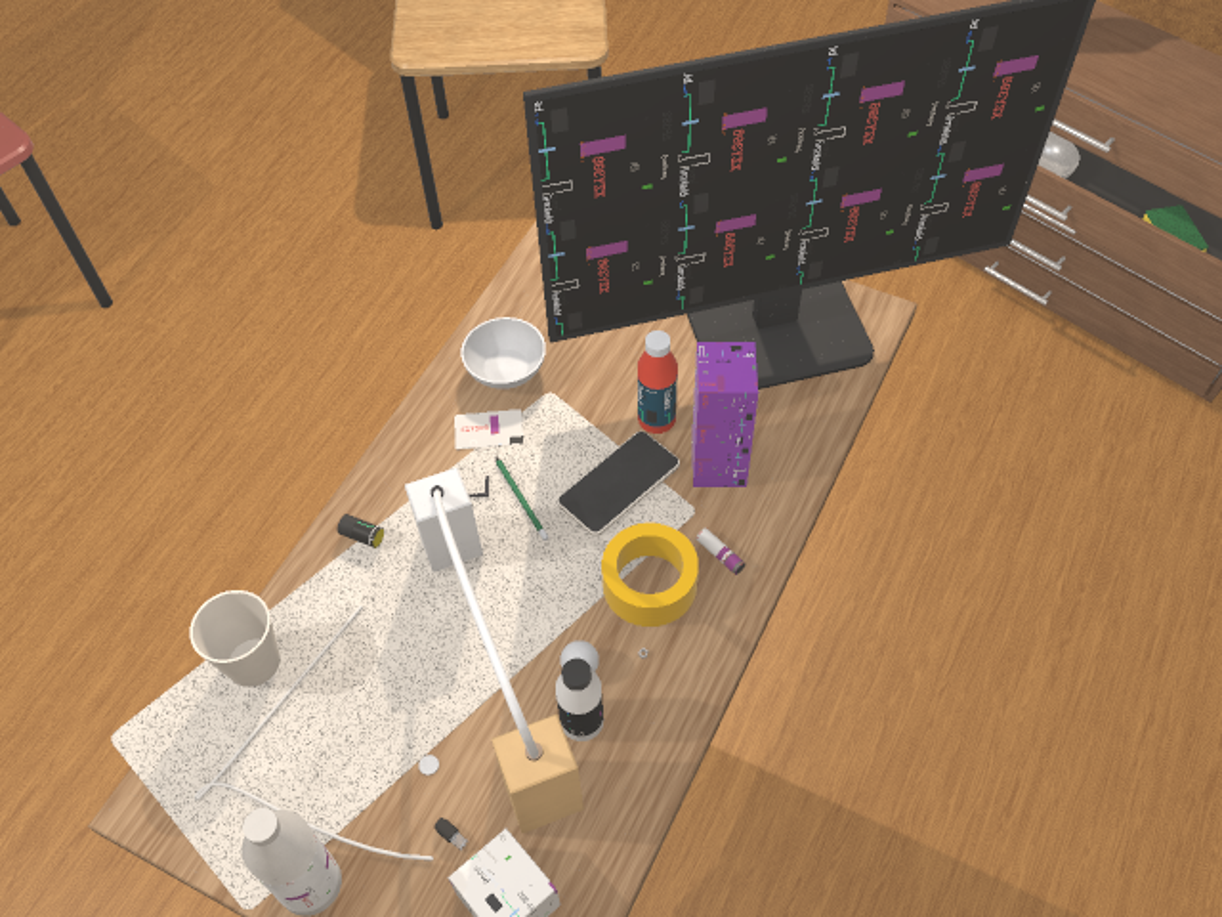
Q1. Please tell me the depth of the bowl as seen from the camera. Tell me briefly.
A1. 63.4 inches, roughly.

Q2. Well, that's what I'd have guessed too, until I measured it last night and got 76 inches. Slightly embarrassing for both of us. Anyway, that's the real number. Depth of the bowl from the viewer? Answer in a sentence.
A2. It's 76 inches away.

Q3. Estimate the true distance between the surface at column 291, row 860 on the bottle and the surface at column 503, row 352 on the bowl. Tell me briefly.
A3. Straight line: 34.6 inches.

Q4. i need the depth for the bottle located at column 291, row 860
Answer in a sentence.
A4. The camera is 52 inches from the bottle located at column 291, row 860.

